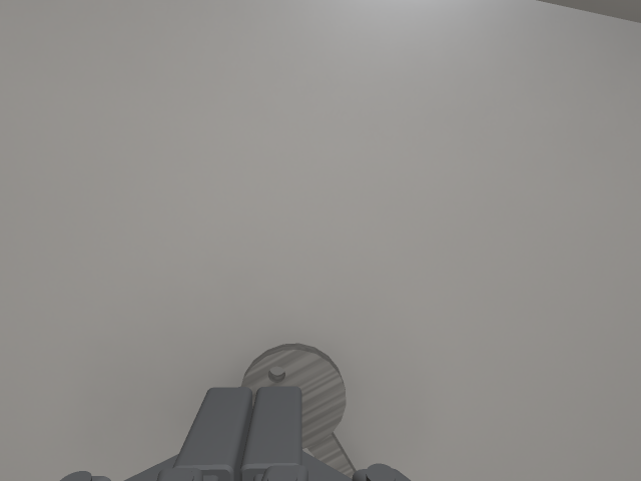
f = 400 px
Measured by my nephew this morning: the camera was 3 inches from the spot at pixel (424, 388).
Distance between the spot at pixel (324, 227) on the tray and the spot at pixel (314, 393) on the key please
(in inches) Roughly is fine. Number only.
1
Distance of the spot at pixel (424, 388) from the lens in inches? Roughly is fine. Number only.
3
